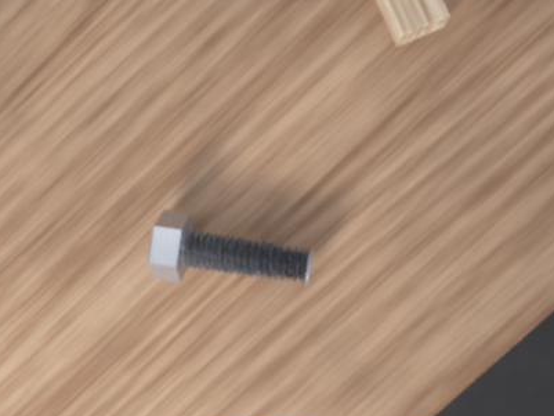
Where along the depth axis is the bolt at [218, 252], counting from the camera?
Estimated at 298 mm.
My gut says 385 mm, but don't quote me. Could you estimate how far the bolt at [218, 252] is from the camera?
The camera is 298 mm from the bolt at [218, 252].
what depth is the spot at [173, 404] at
The depth is 321 mm.
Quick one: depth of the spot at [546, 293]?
Roughly 310 mm.
